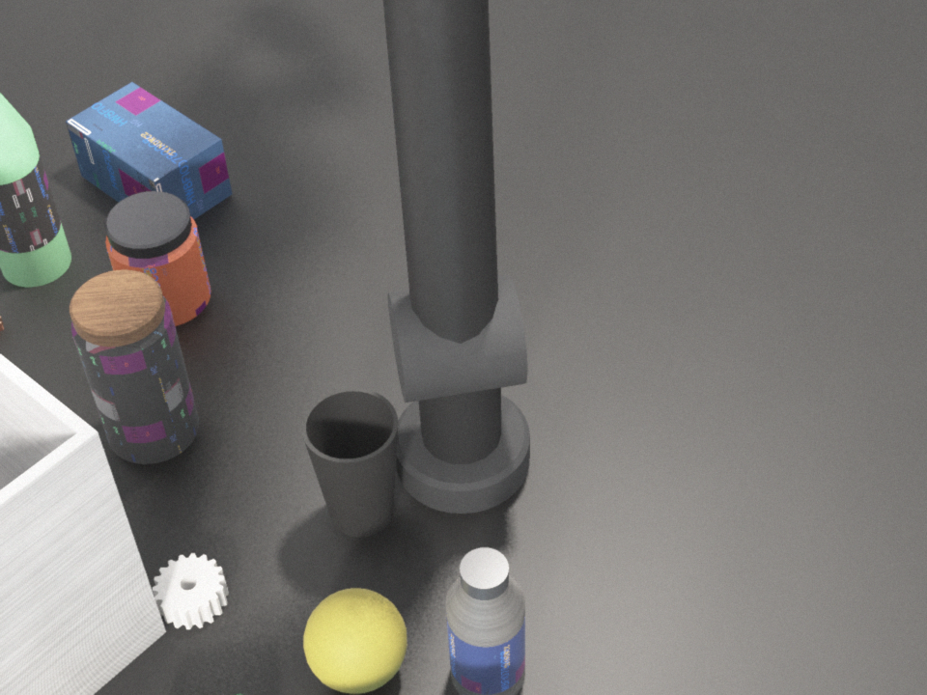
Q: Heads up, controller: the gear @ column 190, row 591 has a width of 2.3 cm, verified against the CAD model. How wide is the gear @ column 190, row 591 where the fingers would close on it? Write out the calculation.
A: Real span ≈ 2.3 cm (as stated)
Answer: 2.3 cm
